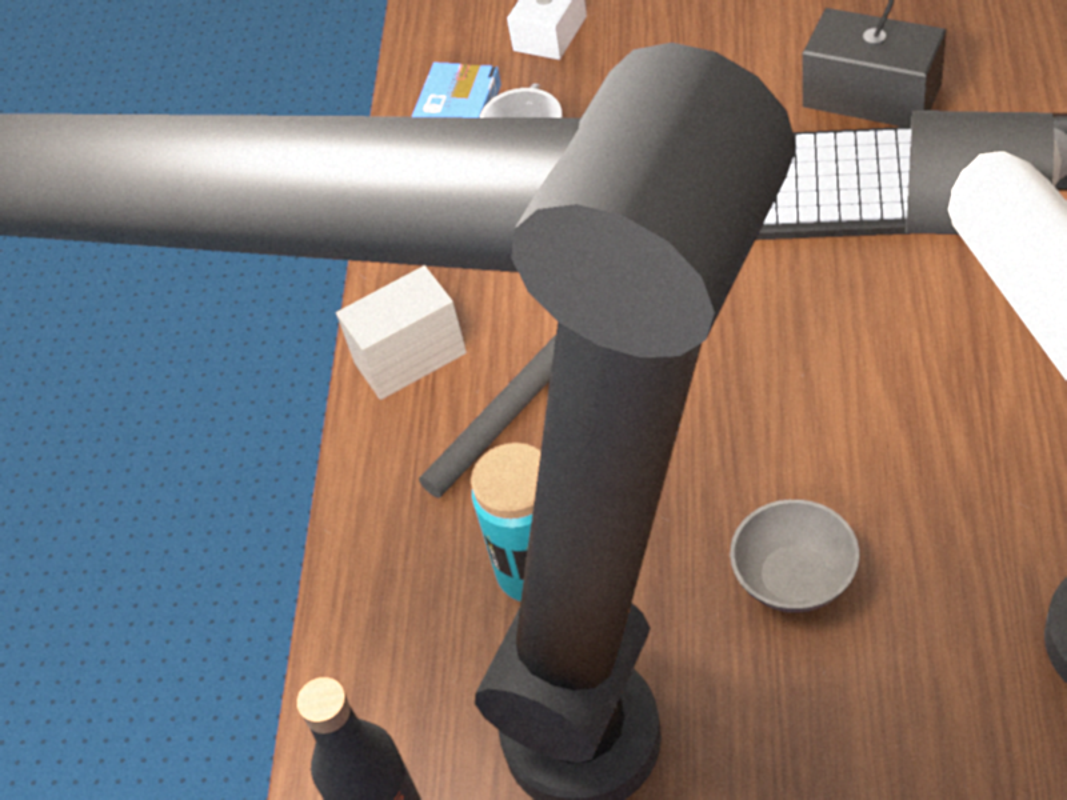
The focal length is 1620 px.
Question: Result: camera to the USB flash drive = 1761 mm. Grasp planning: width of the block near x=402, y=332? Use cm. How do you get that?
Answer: Depth ≈ 141.7 cm
Endpoints: (354, 358), (453, 305)
Span in pixels = √((453 - 354)² + (358 - 305)²) = 112 px
Actual span = depth × span in pixels / focal length = 141.7 × 112 / 1620 = 9.8 cm
